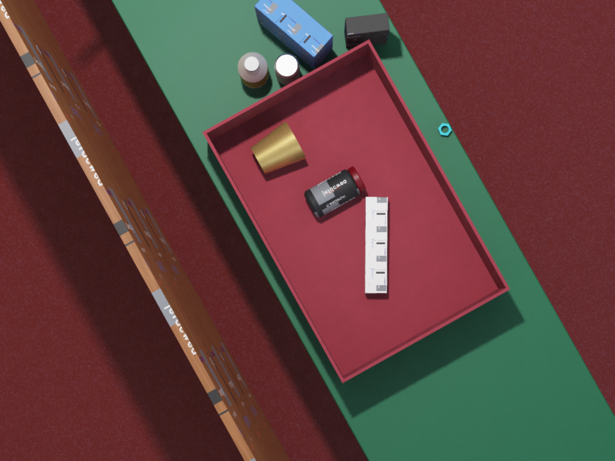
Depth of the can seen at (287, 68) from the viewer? The can seen at (287, 68) sits about 3.85 m away.
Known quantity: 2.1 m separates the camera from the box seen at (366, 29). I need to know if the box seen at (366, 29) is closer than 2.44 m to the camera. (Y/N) Y
